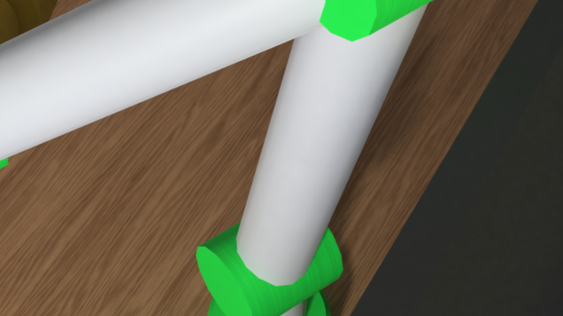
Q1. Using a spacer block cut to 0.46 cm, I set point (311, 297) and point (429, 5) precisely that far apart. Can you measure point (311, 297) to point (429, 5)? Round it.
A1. That 0.46 cm doesn't fit this picture. I'd estimate 36 cm.

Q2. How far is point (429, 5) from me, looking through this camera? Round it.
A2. 117 cm

